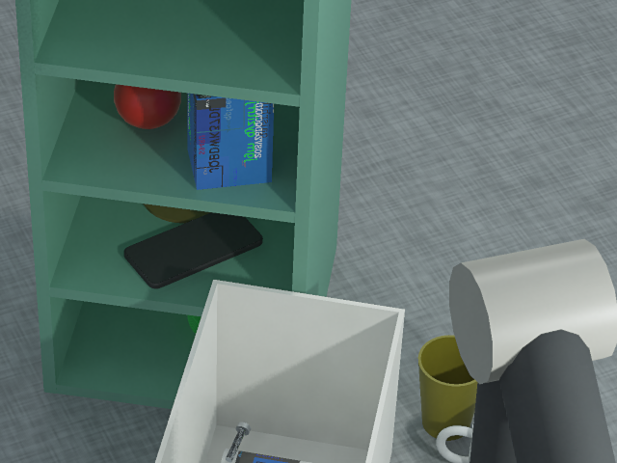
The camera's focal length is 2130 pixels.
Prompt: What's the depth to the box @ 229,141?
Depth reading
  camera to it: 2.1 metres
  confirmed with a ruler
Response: 2.1 metres.

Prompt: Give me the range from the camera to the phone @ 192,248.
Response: 2.28 metres.

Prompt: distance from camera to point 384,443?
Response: 2.15 metres.

